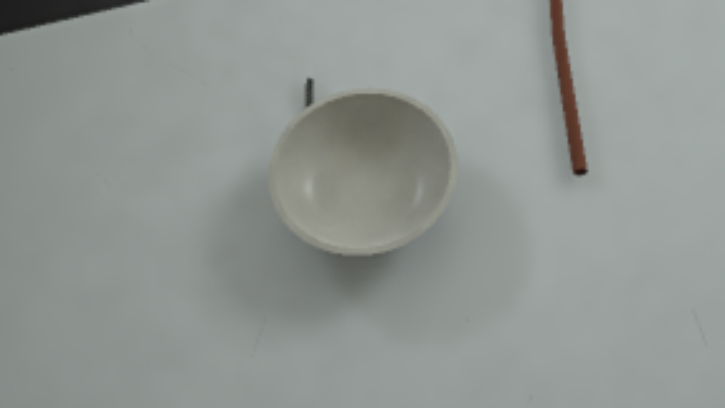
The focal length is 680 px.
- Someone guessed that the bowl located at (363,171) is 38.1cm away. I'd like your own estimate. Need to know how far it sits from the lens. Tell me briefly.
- Roughly 31.4cm from the viewpoint.
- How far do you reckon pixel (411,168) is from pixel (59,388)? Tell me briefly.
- Roughly 17.7cm in a straight line.
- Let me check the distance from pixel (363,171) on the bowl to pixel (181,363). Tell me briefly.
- Straight line: 11.4cm.
